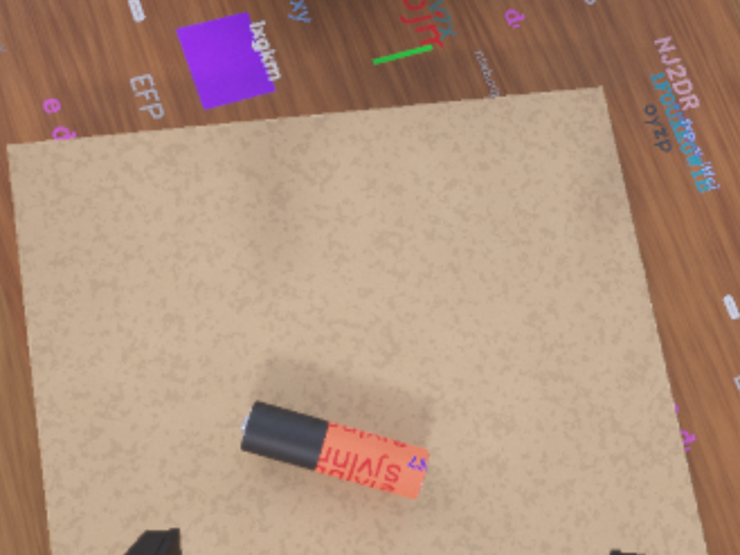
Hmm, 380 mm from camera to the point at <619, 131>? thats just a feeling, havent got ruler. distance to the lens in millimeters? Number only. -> 283
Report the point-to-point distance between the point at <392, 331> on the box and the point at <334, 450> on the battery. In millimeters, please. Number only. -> 43
